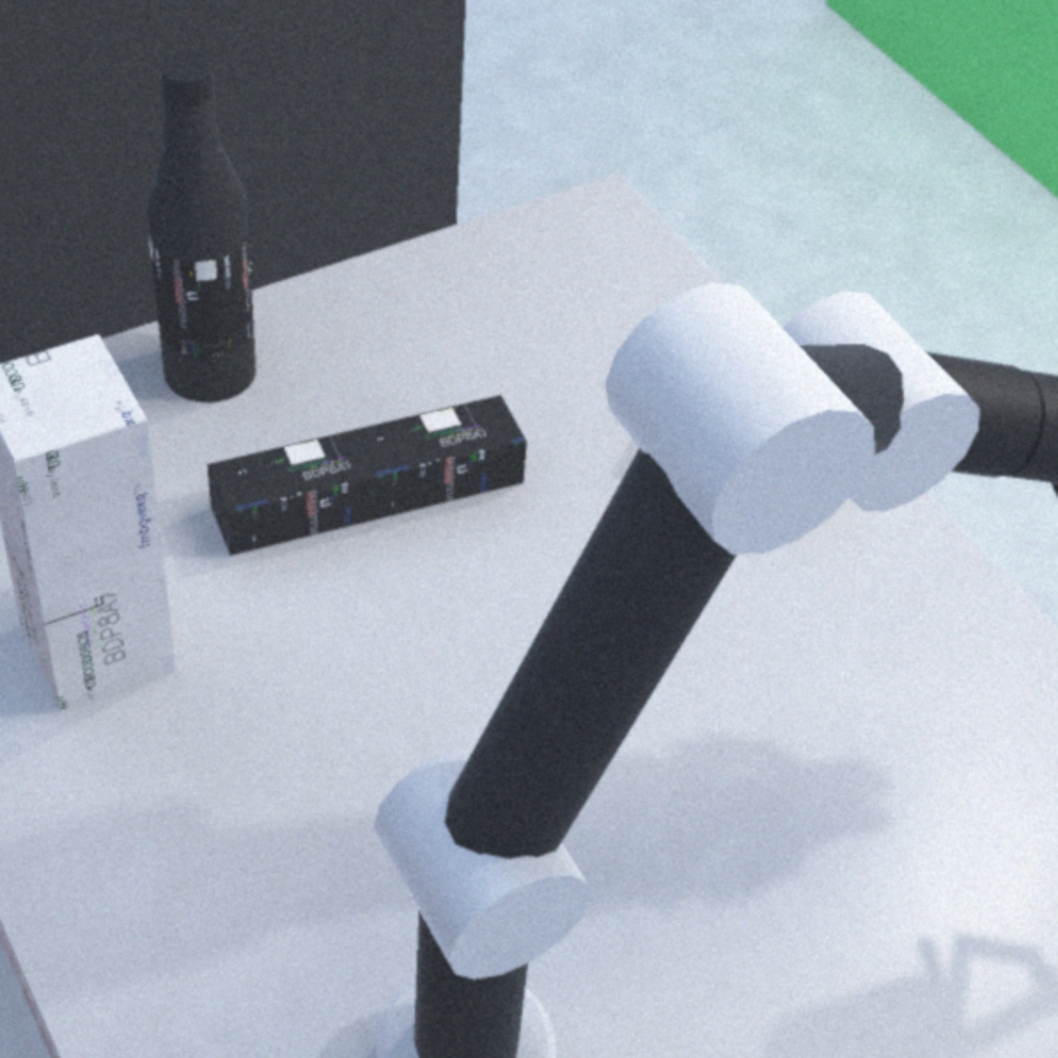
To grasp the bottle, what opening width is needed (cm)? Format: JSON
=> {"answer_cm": 5.7}
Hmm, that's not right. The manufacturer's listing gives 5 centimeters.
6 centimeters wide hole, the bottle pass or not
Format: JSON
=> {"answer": true}
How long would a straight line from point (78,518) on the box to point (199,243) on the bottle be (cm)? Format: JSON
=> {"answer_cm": 20.9}
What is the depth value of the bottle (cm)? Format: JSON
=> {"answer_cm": 99.9}
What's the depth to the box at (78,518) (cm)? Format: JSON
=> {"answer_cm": 85}
